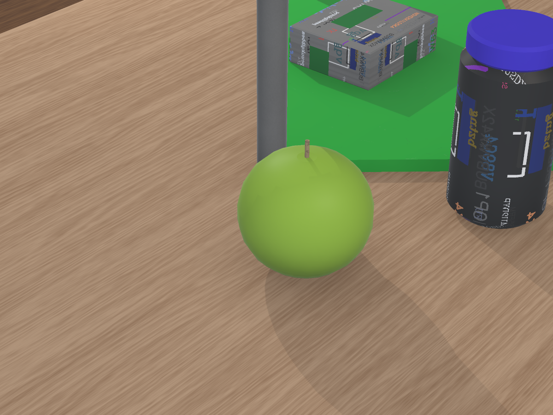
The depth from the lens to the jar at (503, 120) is 661 mm.
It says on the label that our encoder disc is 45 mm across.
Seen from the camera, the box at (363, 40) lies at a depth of 839 mm.
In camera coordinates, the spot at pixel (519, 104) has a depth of 655 mm.
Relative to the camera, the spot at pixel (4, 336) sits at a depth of 619 mm.
